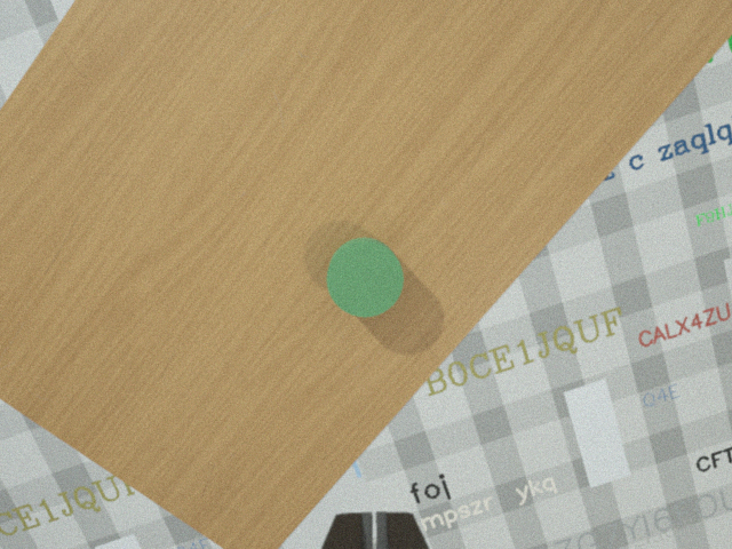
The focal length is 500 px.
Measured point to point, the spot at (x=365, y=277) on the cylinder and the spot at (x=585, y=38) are 195 mm apart.
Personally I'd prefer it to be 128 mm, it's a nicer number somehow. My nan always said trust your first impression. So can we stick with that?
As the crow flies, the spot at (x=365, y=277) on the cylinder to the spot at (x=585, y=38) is 195 mm.
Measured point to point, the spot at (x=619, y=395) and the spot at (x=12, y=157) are 419 mm apart.
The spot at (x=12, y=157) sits 302 mm from the camera.
